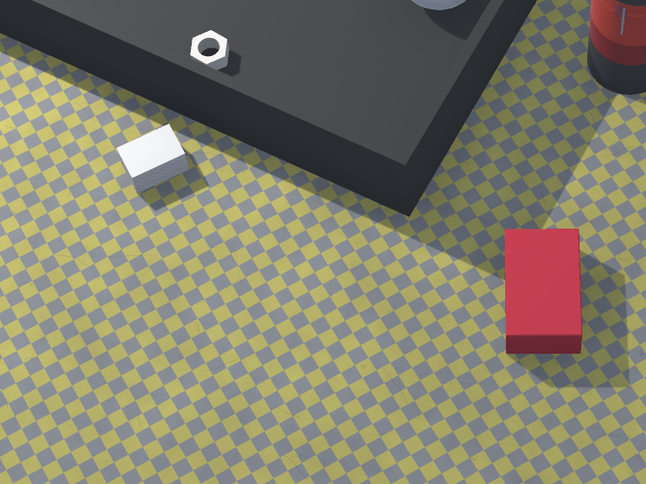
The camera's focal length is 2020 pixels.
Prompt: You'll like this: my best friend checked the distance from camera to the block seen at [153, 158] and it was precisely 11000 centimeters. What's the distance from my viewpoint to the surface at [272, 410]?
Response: It's roughly 136 centimeters from the lens.

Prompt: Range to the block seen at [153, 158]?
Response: I think there's been a mix-up: it looks like 143 centimeters, not 11000 centimeters.

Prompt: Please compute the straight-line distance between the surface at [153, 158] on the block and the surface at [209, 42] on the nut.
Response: Close to 11 centimeters.

